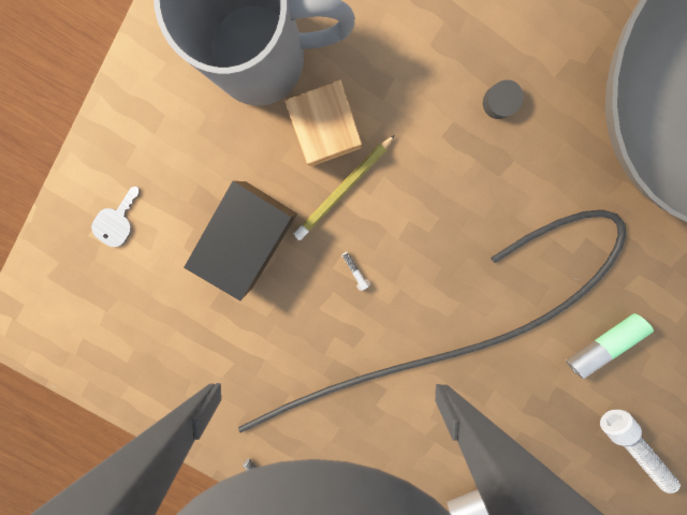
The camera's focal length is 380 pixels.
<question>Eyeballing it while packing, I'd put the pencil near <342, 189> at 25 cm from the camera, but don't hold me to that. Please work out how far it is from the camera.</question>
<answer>29.1 cm.</answer>
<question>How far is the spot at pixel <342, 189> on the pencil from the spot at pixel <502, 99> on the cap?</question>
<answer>13.1 cm.</answer>
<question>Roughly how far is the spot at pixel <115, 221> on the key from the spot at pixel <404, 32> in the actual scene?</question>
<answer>26.1 cm.</answer>
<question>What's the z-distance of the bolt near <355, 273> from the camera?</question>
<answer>30.3 cm.</answer>
